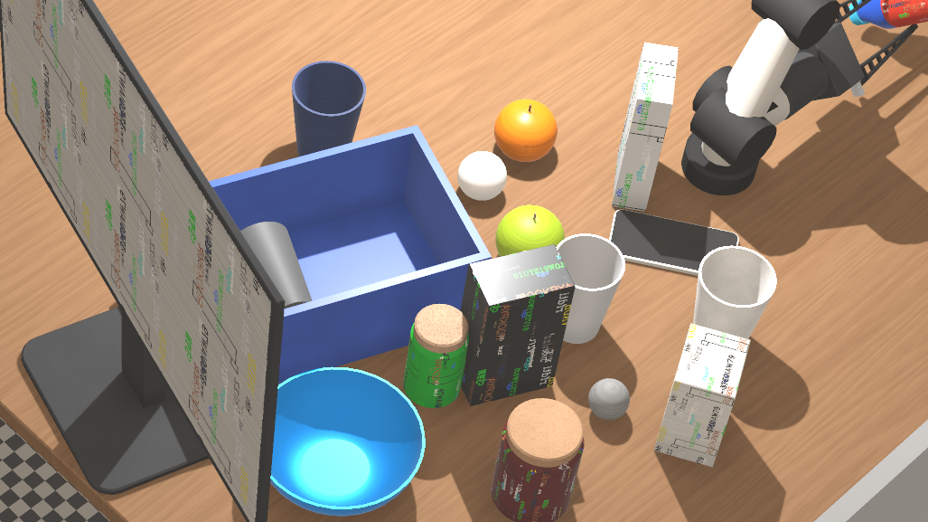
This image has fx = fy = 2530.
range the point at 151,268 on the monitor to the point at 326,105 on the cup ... 1.8 feet
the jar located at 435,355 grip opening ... 0.2 feet
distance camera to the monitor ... 8.1 feet
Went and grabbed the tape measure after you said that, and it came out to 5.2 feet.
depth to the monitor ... 5.2 feet
